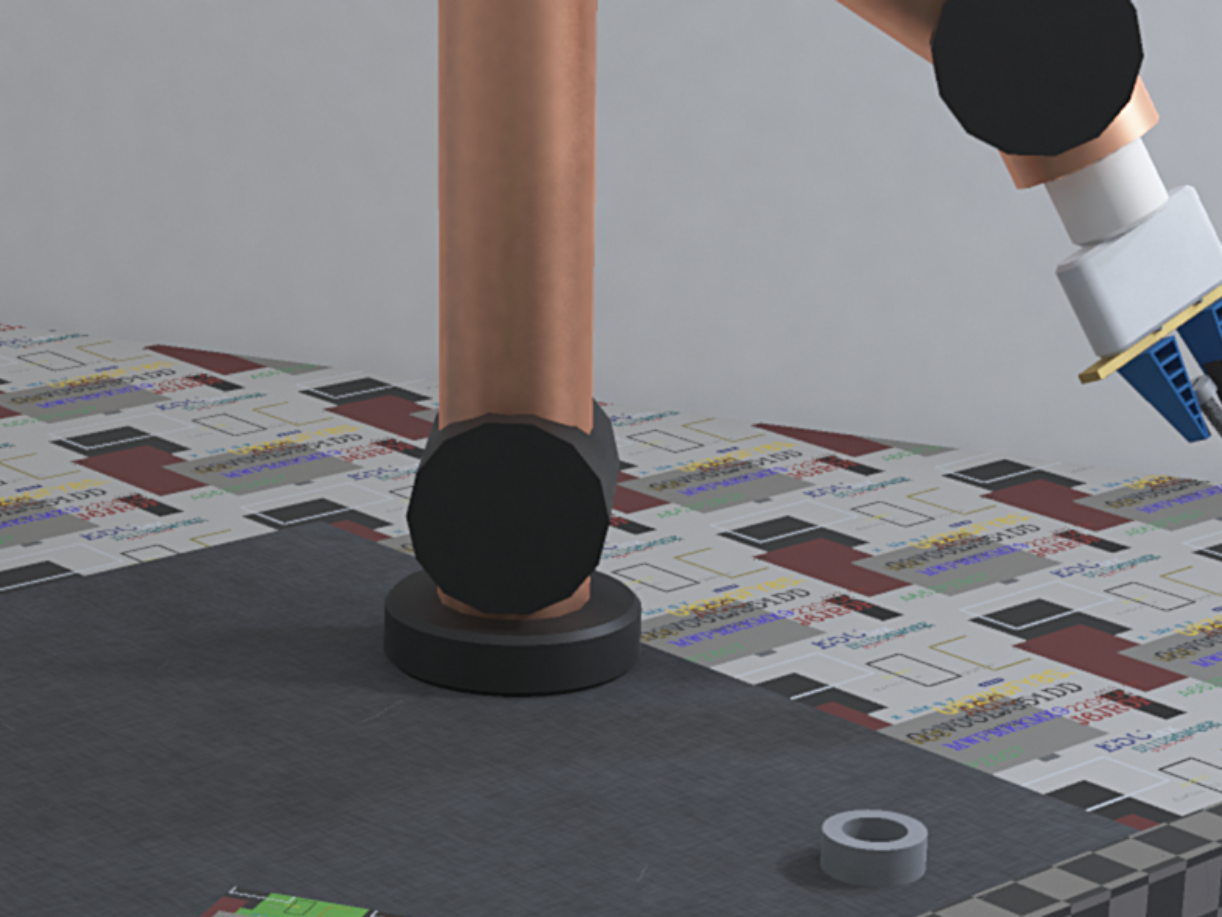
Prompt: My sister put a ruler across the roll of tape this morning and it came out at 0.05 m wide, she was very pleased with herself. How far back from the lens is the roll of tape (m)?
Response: That's 1.75 m.

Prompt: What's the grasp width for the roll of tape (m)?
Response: 0.05 m

